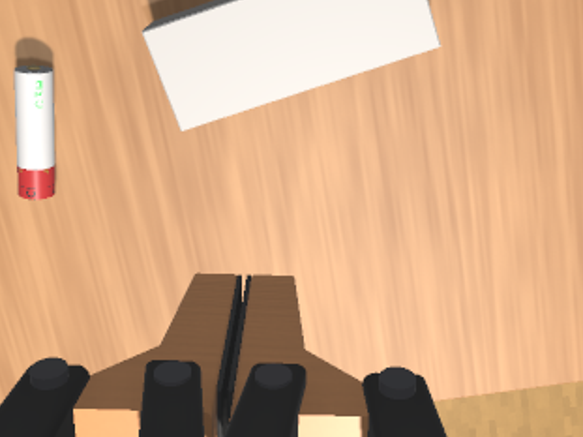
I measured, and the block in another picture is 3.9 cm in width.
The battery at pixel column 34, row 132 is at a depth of 41 cm.
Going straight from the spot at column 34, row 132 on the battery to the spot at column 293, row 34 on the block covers 13.7 cm.
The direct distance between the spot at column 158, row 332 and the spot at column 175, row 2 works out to 18.2 cm.
